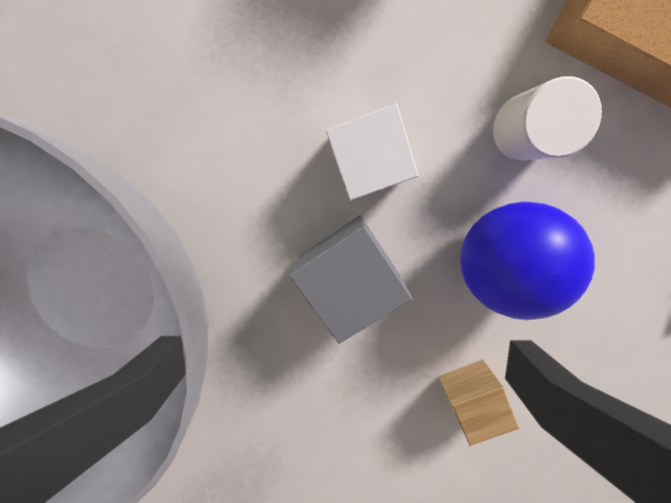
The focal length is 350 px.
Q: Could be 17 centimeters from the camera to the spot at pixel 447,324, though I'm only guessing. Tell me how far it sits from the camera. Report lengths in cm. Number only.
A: 20.8
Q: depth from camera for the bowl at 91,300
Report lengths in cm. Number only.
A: 20.6
